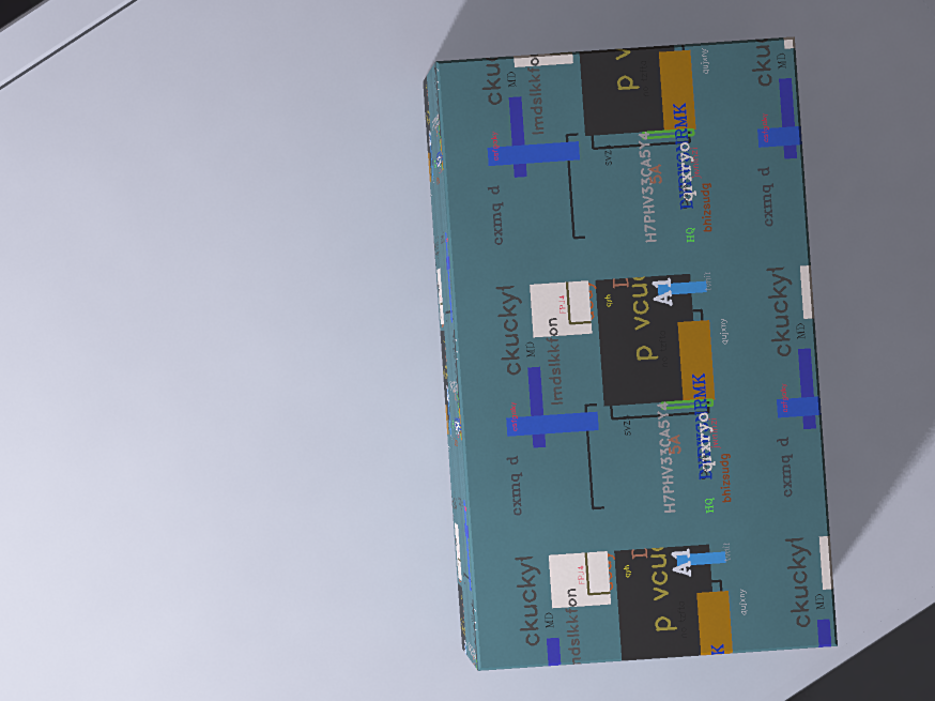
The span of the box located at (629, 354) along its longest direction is 16.5 cm.
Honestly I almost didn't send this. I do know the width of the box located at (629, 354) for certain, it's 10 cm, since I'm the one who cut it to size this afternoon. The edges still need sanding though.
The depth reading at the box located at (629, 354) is 82.4 cm.
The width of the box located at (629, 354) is 10 cm.
